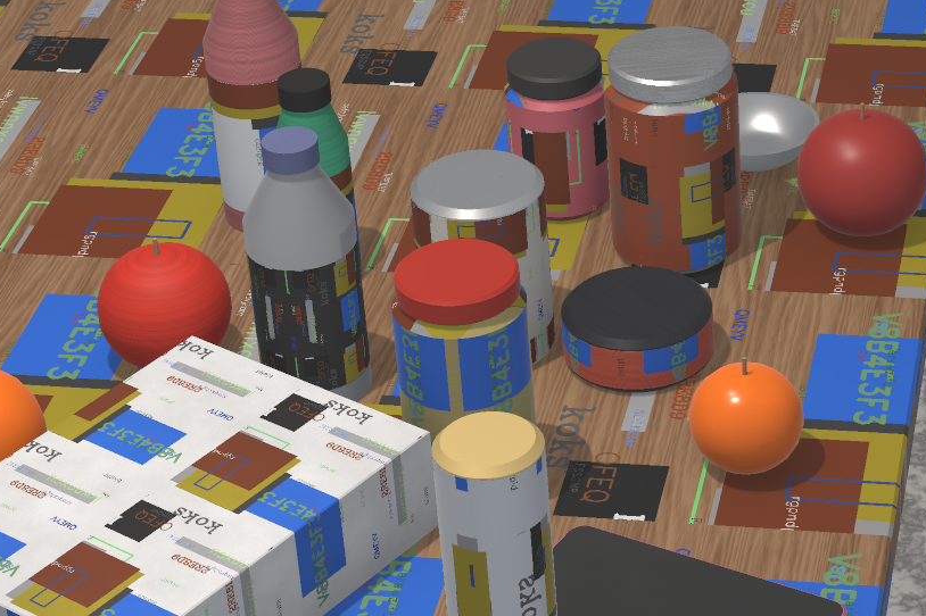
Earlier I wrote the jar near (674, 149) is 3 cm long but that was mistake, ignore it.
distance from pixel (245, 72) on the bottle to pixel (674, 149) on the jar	26 cm
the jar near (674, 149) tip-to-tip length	14 cm
